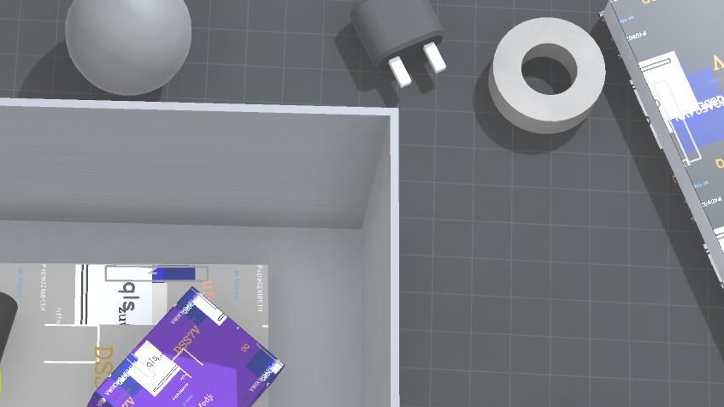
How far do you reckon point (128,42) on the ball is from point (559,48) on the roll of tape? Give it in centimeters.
Just about 25.1 centimetres.
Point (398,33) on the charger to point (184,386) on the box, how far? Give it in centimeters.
Around 25.1 centimetres, point to point.
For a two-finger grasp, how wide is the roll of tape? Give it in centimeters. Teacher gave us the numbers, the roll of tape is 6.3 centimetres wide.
The stated value is 6.3 centimetres.
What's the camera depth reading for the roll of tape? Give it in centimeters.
124.7 centimetres.
